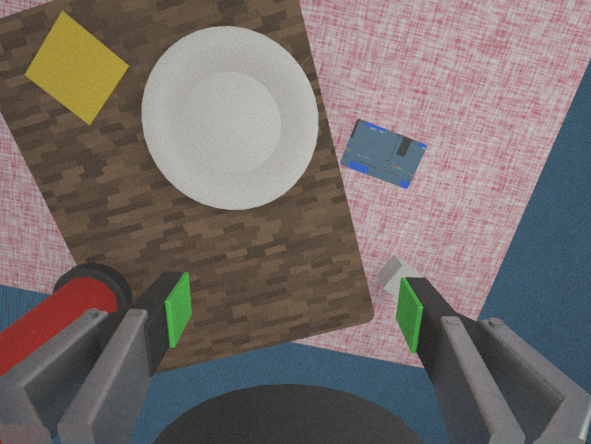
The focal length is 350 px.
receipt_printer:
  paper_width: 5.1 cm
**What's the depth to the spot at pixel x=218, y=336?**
~47 cm.

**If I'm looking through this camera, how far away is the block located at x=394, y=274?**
~40.8 cm.

